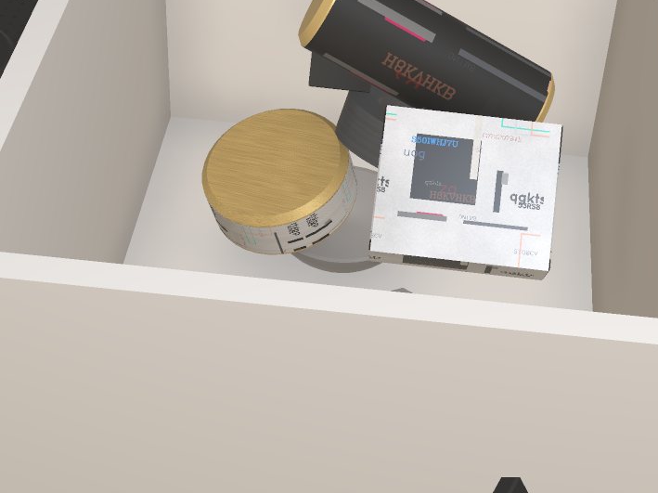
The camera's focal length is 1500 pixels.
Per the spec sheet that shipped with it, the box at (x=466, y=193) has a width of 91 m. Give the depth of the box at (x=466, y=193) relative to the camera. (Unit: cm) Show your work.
91 m can't be right, so I'll go by the picture.
Actual size ≈ 9.1 cm
Edge pixels: (376, 182), (555, 202)
Size in pixels = √((555 - 376)² + (202 - 182)²) = 180 px
Depth = focal length × actual size / size in pixels = 1500 × 9.1 / 180 = 75.8 cm
